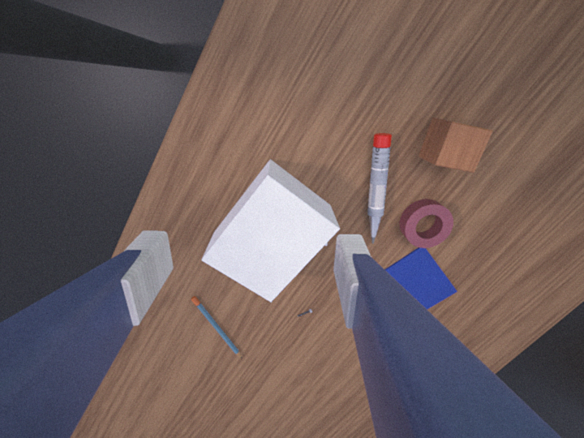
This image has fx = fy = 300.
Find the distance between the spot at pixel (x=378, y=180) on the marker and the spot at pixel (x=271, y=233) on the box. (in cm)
13.3
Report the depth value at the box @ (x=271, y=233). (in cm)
30.1
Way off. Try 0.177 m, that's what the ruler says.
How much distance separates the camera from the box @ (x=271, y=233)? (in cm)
17.7
